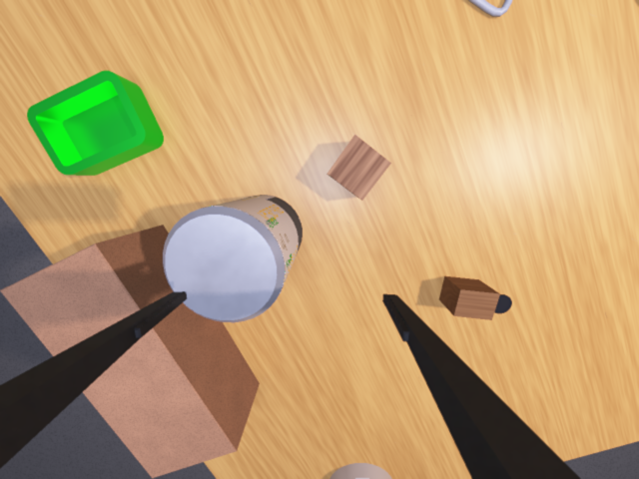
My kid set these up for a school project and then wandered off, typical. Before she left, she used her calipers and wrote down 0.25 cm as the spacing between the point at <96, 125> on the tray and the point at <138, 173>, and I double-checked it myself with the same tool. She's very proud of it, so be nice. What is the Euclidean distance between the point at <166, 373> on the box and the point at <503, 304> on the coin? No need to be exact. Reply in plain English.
I get 33 cm.
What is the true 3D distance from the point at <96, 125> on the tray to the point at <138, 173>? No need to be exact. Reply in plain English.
About 5 cm, going by the photo. Is 0.25 cm a typo?
